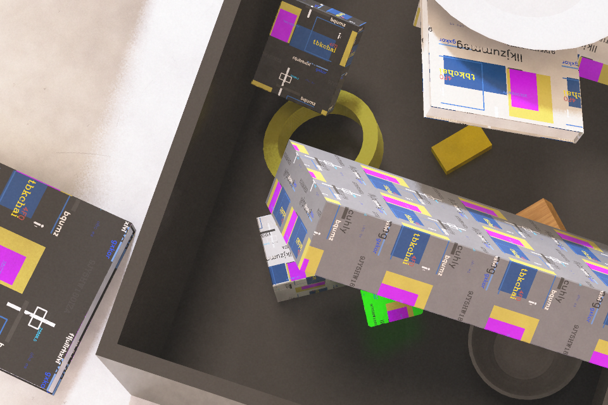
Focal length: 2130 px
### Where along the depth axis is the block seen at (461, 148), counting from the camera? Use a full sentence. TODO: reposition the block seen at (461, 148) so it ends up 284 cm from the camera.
The camera is separated from the block seen at (461, 148) by 190 cm.

